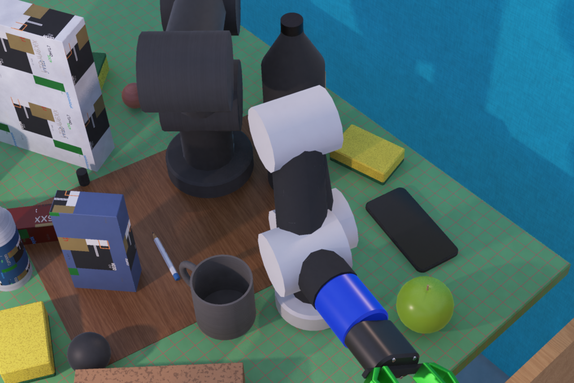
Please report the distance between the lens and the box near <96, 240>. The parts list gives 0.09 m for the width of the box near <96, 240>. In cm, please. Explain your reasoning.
True span = 9.0 cm (from the question)
Edge pixels: (62, 249), (132, 232)
Span in the image = √((132 - 62)² + (249 - 232)²) = 72 px
Focal length ≈ 950 px
Distance from the camera = focal length · true span / span in the image = 950 · 9.0 / 72 = 118.8 cm
